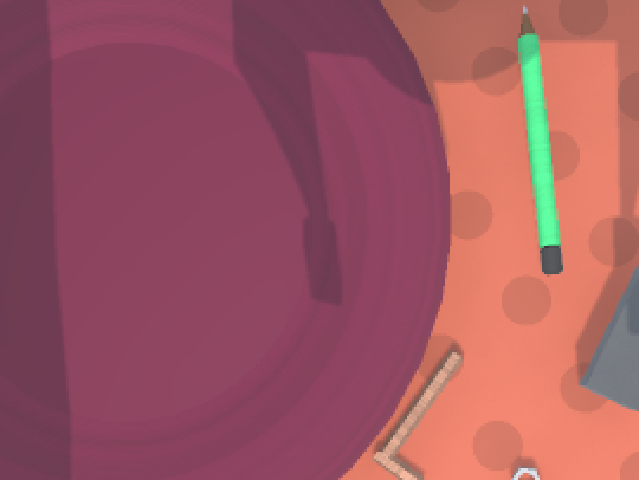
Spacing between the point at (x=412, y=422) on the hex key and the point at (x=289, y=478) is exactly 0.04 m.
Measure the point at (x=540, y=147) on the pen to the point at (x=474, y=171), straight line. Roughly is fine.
Straight line: 0.02 m.

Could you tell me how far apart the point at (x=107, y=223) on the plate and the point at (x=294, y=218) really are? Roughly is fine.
It comes to 0.06 m.

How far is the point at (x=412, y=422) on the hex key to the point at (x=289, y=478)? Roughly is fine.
It's 0.04 m, as stated.

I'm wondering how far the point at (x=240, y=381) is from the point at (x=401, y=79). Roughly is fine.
I get 0.1 m.

